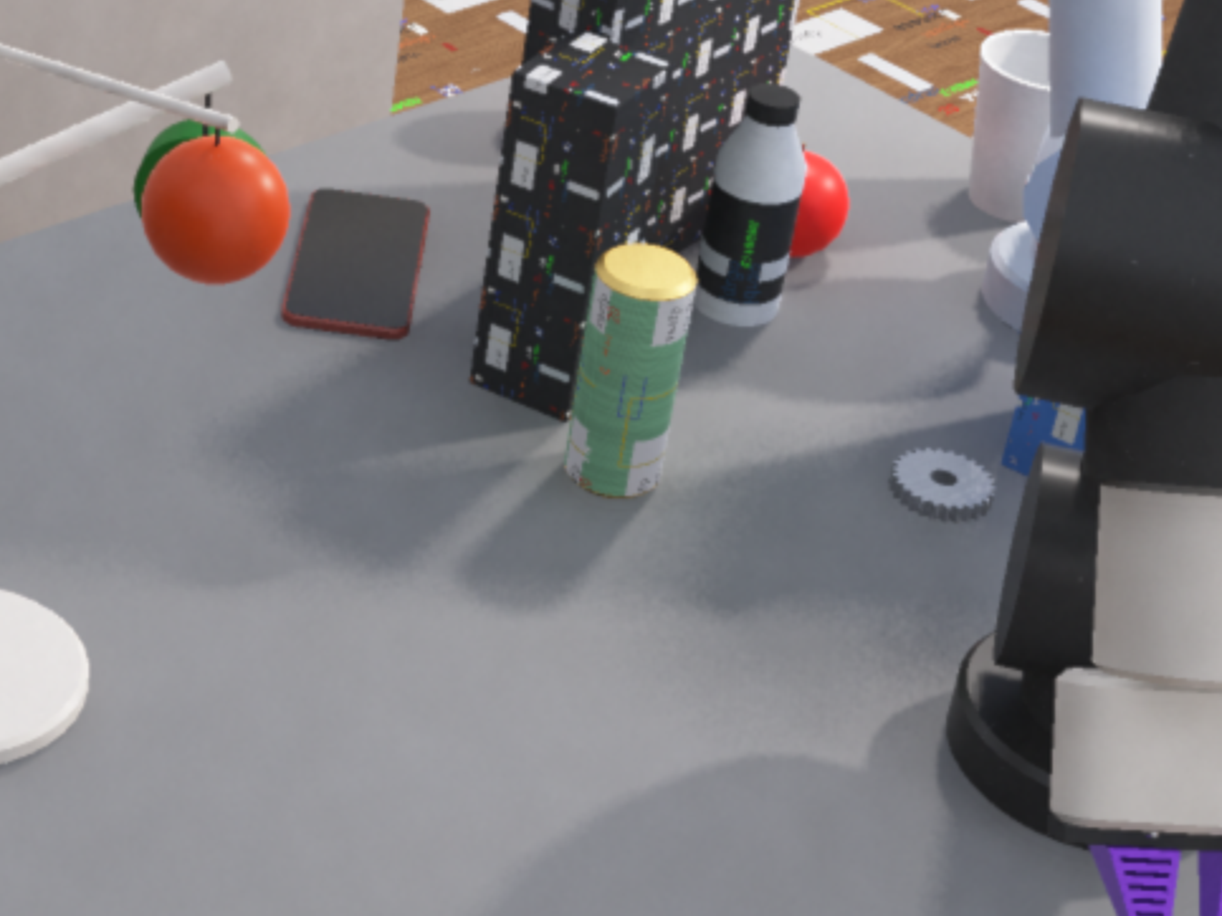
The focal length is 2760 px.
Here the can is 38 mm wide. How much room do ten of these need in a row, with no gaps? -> 380 mm
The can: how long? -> 103 mm
